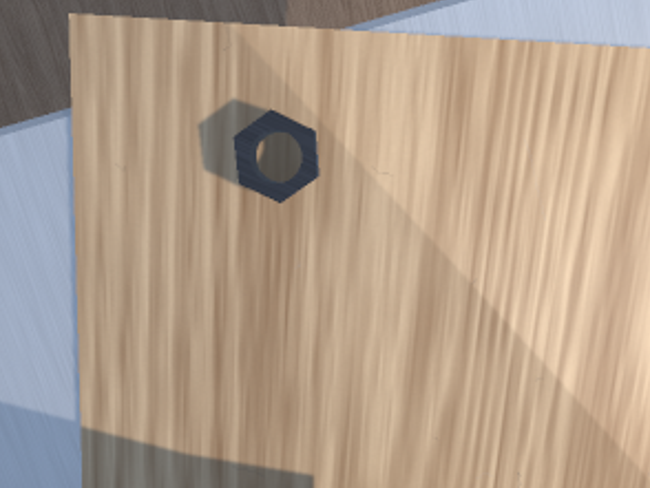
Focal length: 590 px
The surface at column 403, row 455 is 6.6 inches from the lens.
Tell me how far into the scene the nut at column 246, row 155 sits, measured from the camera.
around 5.8 inches
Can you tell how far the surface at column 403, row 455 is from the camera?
6.6 inches
